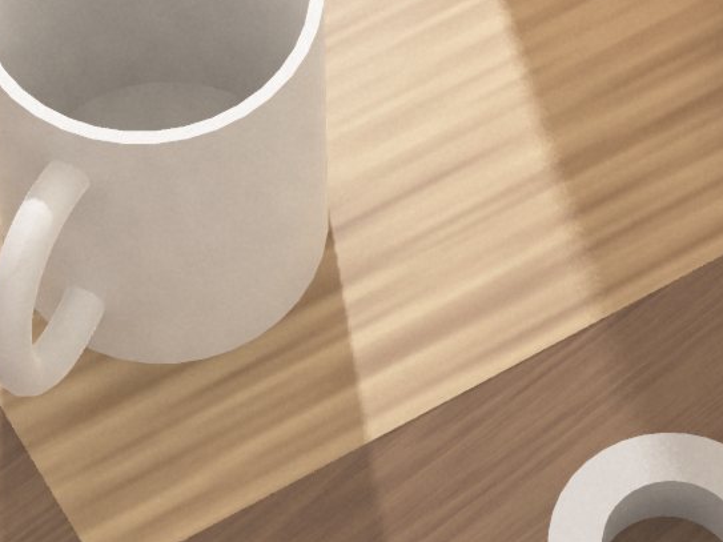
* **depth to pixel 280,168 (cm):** 84.8
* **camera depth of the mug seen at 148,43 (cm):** 91.8
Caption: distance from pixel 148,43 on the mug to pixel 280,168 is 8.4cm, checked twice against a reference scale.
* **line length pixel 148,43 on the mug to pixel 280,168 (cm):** 8.4
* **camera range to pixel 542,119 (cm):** 93.7
